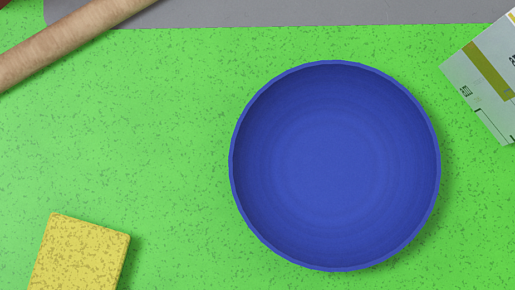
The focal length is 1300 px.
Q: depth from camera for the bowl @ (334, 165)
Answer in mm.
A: roughly 947 mm
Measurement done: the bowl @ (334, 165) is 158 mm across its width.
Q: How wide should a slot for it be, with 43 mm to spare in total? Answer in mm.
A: 201 mm
